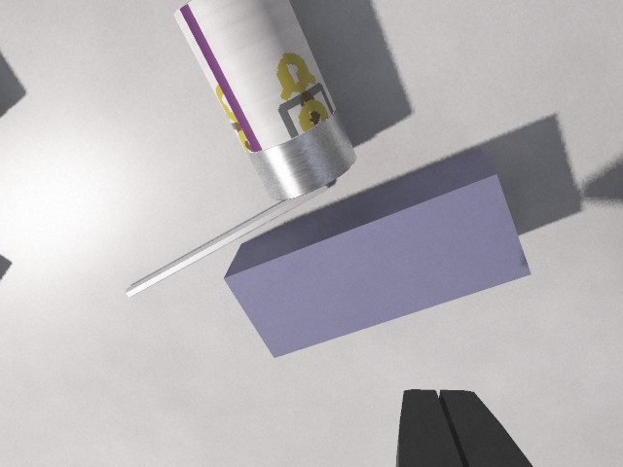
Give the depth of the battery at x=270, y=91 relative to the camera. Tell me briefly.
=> 12 centimetres from the camera.
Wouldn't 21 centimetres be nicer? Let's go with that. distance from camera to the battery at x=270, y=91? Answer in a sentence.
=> That's 12 centimetres.
